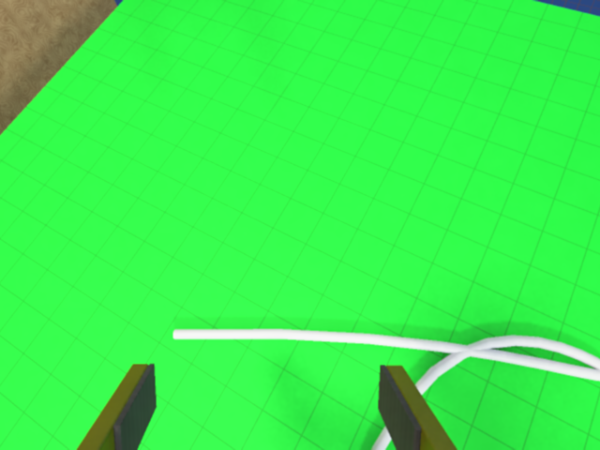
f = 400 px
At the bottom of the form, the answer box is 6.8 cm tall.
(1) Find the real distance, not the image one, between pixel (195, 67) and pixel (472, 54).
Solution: Estimated: 19.5 cm.
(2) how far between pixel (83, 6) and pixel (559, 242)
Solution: It comes to 59.5 cm.
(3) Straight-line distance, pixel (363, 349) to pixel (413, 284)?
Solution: I'd say 4.5 cm.
